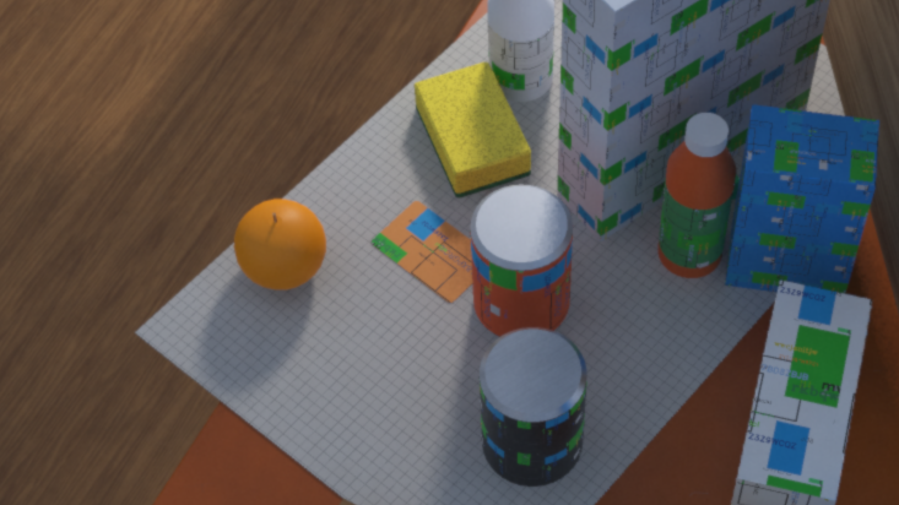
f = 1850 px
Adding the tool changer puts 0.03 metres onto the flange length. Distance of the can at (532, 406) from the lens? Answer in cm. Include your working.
Actual span ≈ 7.0 cm
Edge pixels: (481, 406), (584, 406)
Apparent span = 584 - 481 = 103 px
Depth = focal length * actual span / apparent span = 1850 * 7.0 / 103 = 125.7 cm
